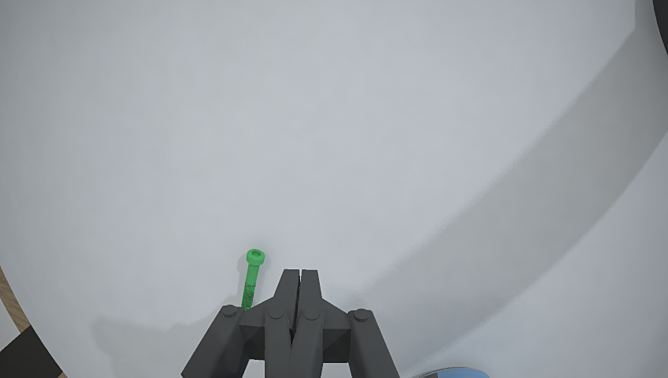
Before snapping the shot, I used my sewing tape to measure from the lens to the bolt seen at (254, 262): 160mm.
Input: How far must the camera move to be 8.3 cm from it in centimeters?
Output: 7.7 cm
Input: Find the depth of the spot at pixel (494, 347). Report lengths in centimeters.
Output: around 17.2 cm
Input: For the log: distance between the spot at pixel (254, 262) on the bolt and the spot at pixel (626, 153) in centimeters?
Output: around 22.9 cm
